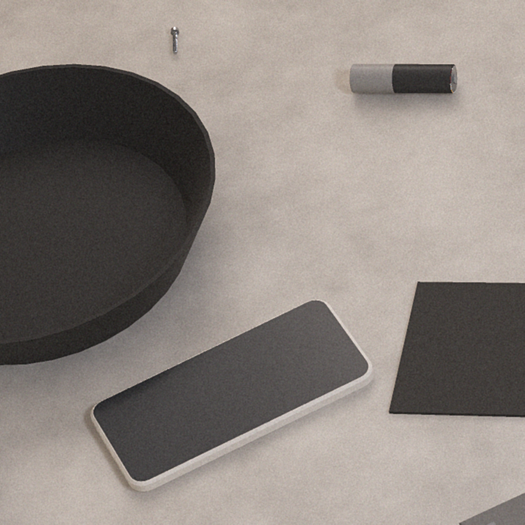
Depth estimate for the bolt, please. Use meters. approximately 2.04 m
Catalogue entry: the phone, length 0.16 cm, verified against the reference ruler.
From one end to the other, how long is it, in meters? That 0.16 cm doesn't fit this picture. I'd estimate 0.16 m.
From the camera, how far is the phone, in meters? approximately 1.8 m
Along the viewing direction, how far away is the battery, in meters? approximately 1.94 m
